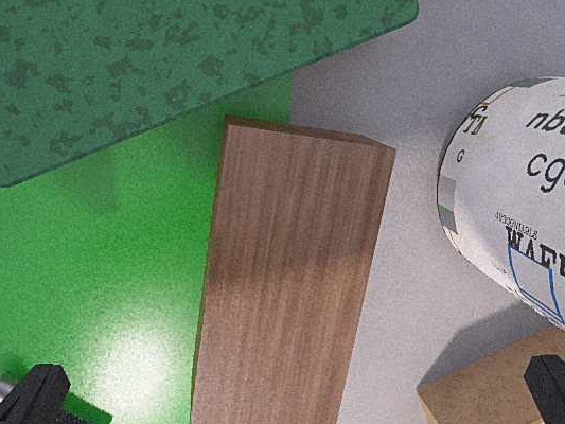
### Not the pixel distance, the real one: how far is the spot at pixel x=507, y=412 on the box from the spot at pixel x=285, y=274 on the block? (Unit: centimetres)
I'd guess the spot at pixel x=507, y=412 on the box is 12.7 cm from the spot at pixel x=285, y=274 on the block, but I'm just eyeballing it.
9.1cm

